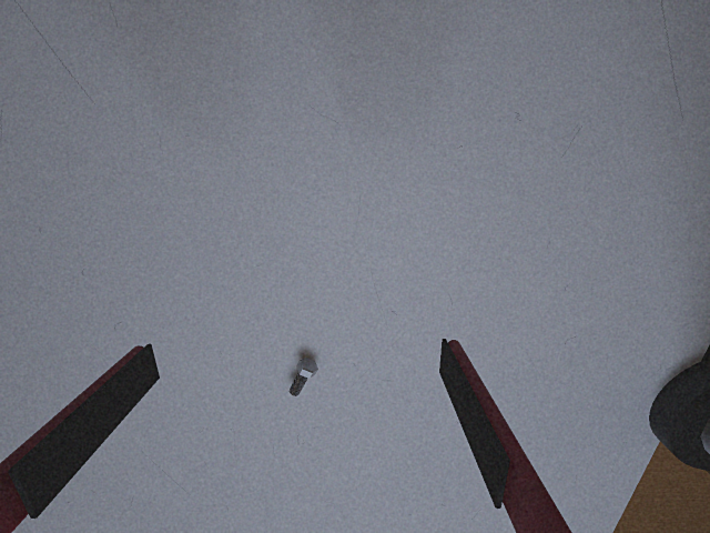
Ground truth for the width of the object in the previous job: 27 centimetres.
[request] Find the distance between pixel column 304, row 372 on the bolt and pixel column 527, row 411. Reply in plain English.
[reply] I get 17 centimetres.
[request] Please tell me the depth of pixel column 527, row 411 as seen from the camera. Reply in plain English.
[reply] It's about 23 centimetres away.
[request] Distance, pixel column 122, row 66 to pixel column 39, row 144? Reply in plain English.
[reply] About 7 centimetres.
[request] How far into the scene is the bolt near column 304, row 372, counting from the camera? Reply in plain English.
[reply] It's roughly 21 centimetres from the lens.
